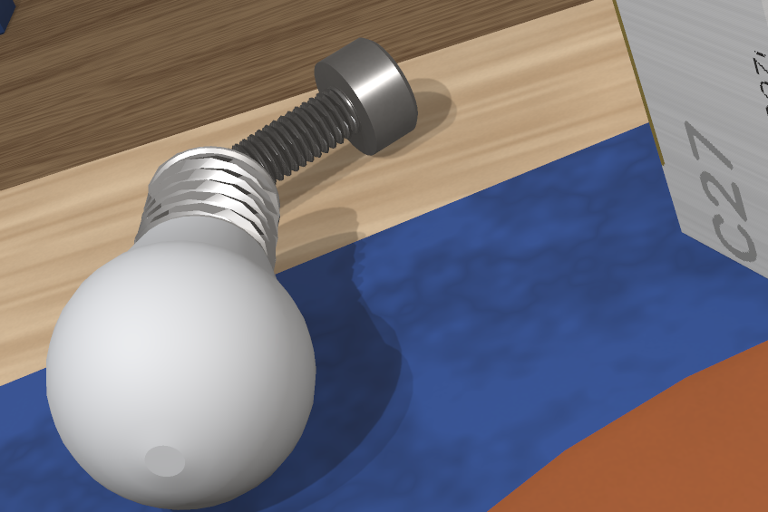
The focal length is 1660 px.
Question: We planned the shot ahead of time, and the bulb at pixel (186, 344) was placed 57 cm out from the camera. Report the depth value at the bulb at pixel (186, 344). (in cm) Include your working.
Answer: Distance from the camera ≈ 57.0 cm (as stated)
No estimate is needed, so the answer is 57.0 cm.
